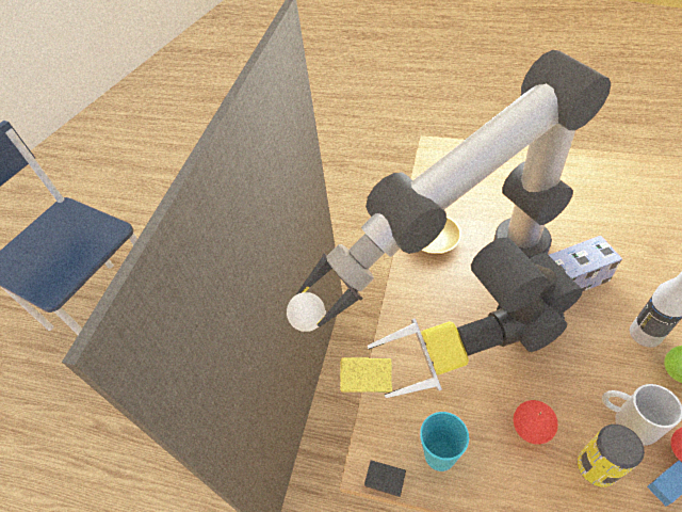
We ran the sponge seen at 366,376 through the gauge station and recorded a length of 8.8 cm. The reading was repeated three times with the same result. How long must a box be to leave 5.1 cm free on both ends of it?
19 cm.

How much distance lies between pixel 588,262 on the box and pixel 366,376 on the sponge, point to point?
About 52.5 cm.

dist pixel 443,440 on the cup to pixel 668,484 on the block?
About 36 cm.

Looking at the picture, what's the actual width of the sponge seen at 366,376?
About 5.5 cm.

